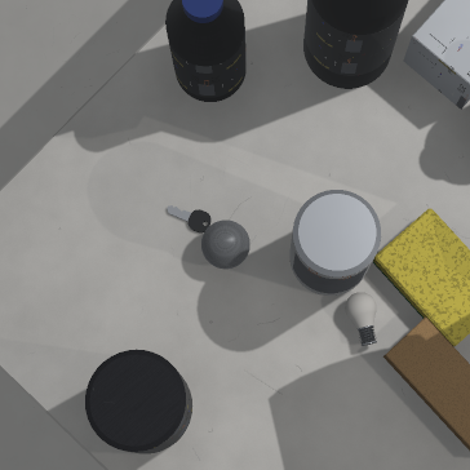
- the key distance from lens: 116.1 centimetres
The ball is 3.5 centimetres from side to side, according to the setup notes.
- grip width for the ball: 3.5 centimetres
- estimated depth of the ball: 102.2 centimetres
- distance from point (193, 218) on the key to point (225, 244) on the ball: 4.9 centimetres
